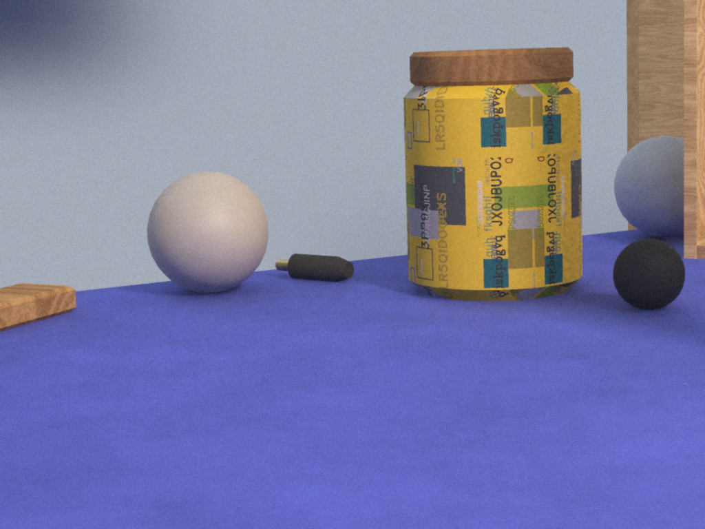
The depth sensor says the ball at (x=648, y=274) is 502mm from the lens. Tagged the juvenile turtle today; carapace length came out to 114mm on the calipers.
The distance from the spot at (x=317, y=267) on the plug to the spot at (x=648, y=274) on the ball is 147mm.
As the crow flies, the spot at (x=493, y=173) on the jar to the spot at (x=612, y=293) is 65mm.
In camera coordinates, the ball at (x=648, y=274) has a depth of 502mm.
